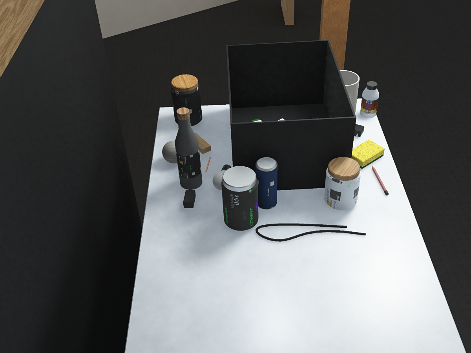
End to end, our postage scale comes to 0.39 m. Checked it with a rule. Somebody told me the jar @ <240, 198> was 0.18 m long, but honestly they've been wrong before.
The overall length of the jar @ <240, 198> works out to 0.16 m.
